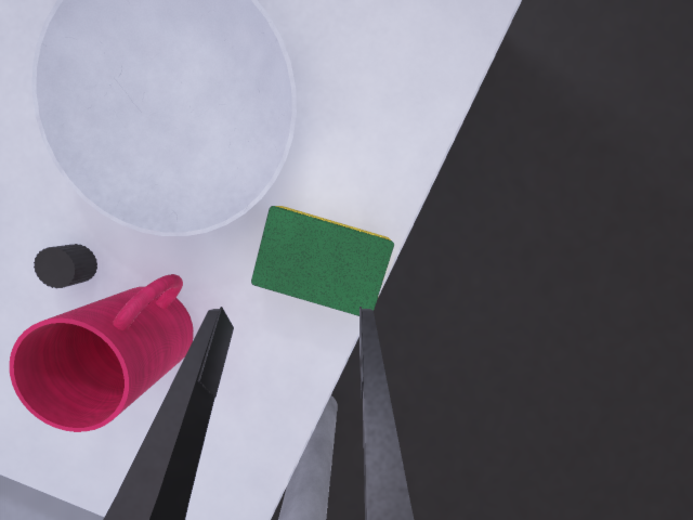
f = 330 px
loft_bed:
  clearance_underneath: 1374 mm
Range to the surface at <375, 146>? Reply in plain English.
The surface at <375, 146> sits about 256 mm away.

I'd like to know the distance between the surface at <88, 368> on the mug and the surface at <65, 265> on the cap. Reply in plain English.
My estimate is 82 mm.

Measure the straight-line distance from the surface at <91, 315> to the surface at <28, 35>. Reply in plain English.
It comes to 227 mm.

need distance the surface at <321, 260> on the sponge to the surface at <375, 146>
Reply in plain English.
The distance is about 100 mm.

